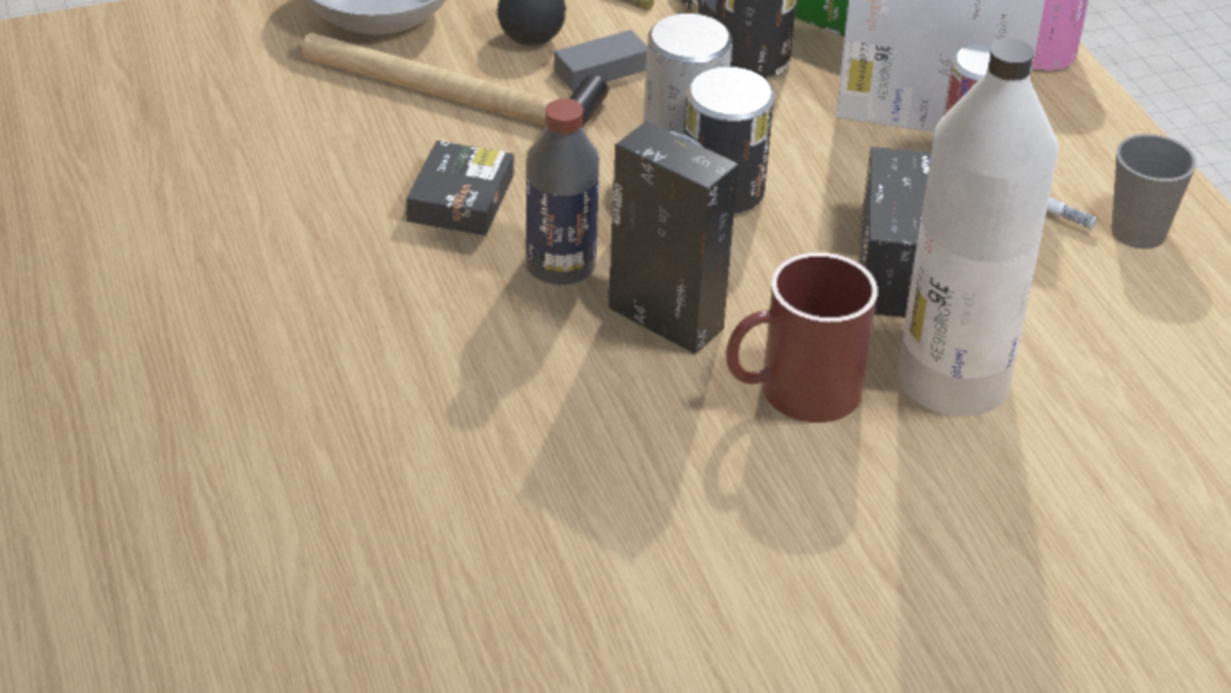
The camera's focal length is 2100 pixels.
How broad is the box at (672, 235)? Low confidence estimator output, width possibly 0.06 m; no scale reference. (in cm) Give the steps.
Depth ≈ 164.6 cm
Endpoints: (611, 232), (731, 243)
Apparent span = sqrt((731 - 611)^2 + (243 - 232)^2) = 121 px
Physical span = depth * apparent span / focal length = 164.6 * 121 / 2100 = 9.5 cm
